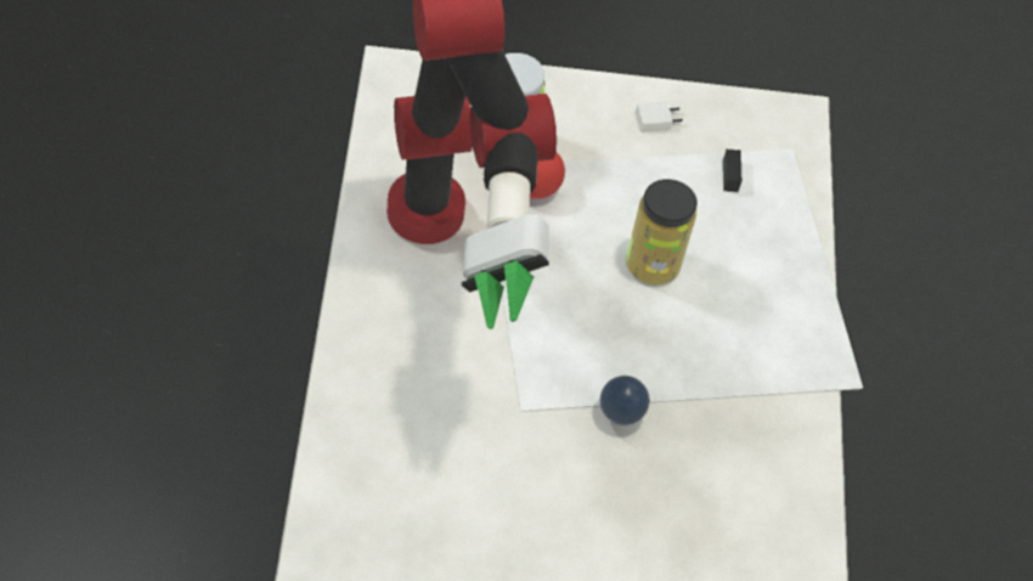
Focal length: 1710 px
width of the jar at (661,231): 0.06m
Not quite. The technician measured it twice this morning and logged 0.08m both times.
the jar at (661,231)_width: 0.08m
